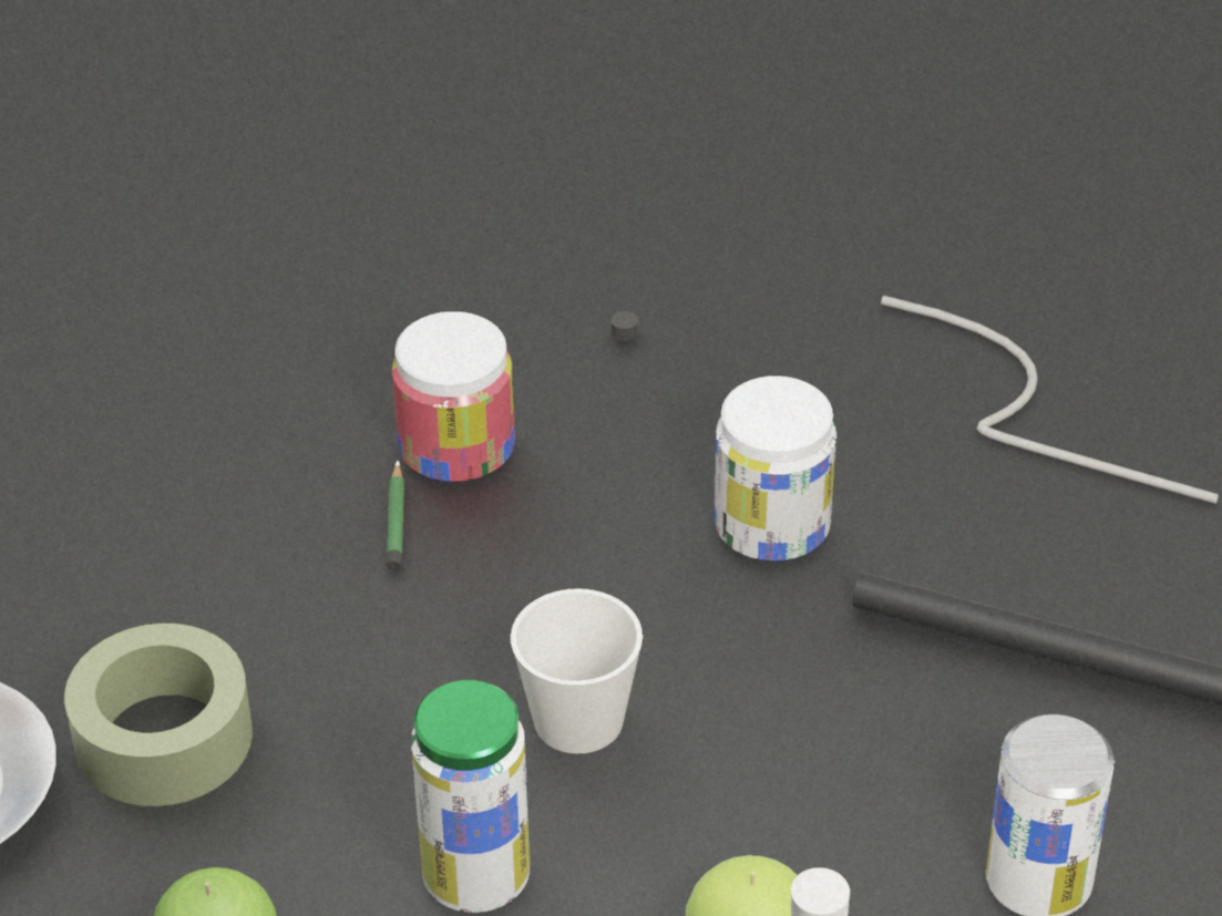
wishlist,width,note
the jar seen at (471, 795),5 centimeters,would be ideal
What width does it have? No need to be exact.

~6 centimeters

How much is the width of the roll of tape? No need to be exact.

~11 centimeters

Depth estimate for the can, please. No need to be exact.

~168 centimeters

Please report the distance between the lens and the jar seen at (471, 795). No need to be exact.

~167 centimeters

